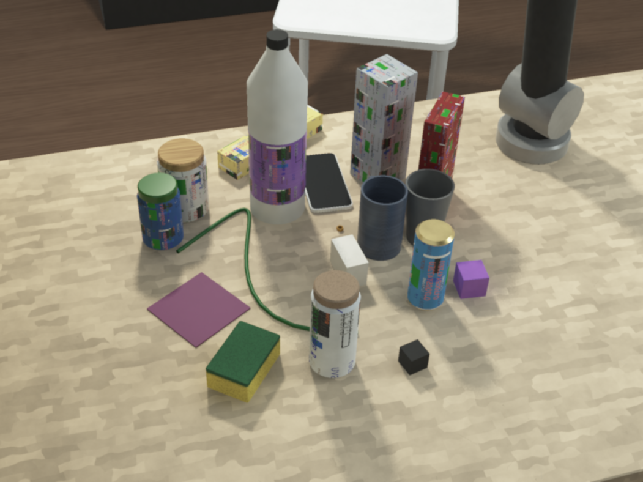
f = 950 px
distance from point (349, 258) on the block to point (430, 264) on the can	13 centimeters
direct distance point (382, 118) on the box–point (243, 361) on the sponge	46 centimeters
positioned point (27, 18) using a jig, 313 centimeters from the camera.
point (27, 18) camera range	313 centimeters
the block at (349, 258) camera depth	137 centimeters
